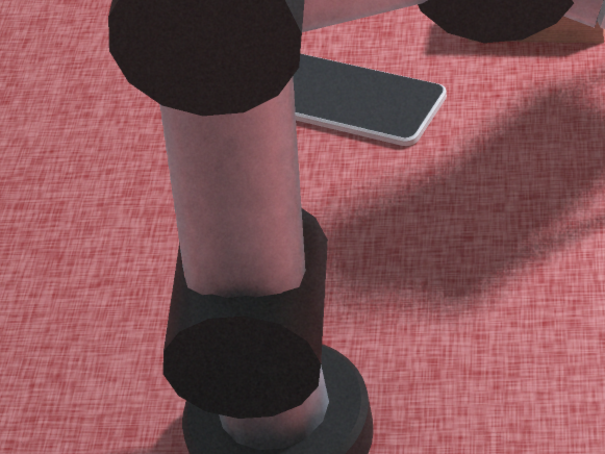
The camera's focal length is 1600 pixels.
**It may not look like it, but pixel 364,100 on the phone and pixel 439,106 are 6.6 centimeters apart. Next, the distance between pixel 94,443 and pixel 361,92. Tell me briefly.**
Straight-line distance, pixel 94,443 to pixel 361,92: 41.1 centimeters.

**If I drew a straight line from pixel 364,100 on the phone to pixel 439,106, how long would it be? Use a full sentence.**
Between pixel 364,100 on the phone and pixel 439,106, the distance is 6.6 centimeters.

